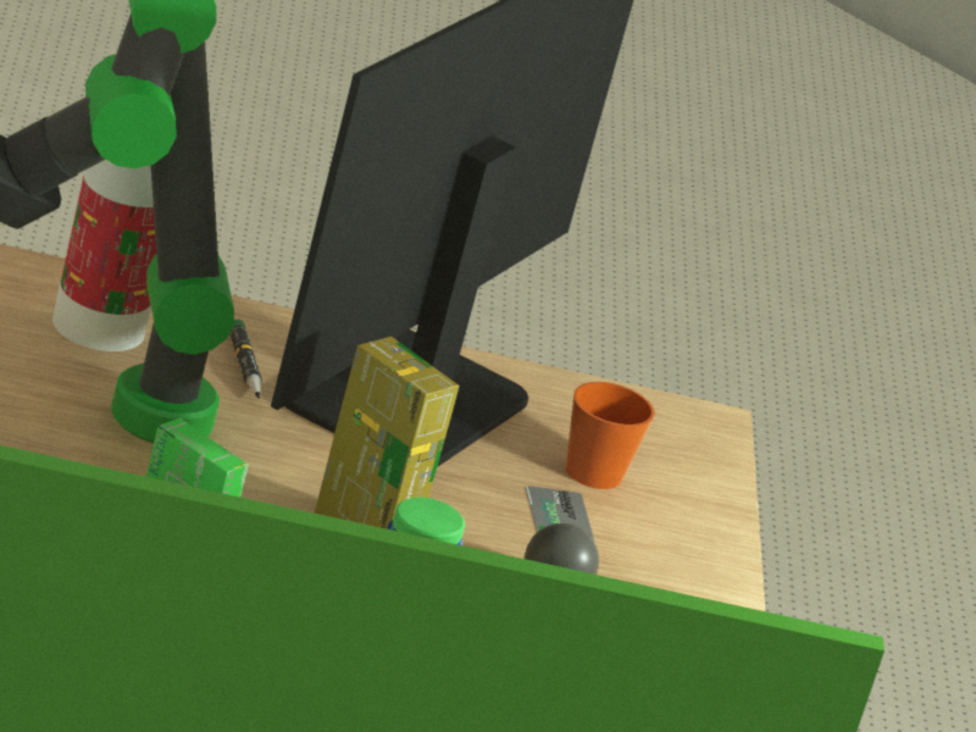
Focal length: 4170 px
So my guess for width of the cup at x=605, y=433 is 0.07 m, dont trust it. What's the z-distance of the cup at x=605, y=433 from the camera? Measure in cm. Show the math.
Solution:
True size: about 6.7 cm
Opposite edges: (571, 419), (635, 451)
Size in the image = sqrt((635 - 571)^2 + (451 - 419)^2) = 72 px
Depth = focal length * true size / size in the image = 4170 * 6.7 / 72 = 388.0 cm
